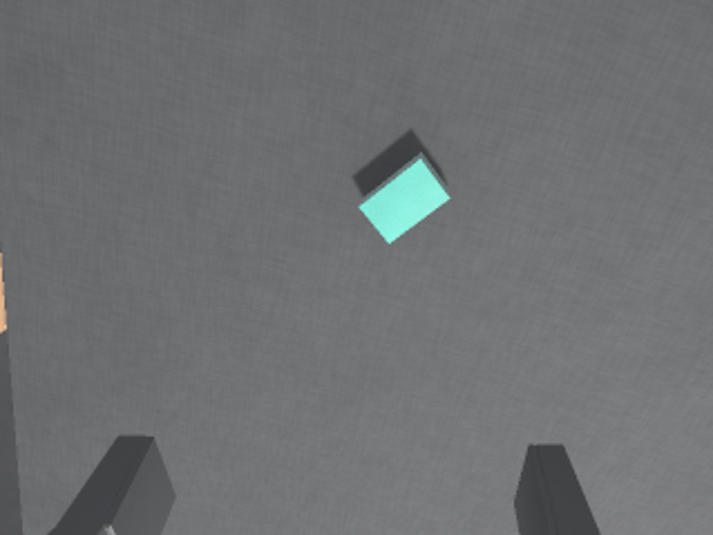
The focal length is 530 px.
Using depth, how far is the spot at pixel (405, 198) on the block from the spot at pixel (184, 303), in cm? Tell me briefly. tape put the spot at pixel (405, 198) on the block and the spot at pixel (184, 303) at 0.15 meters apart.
It comes to 15 centimeters.
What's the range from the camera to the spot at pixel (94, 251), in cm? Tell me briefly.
Depth: 31.9 centimeters.
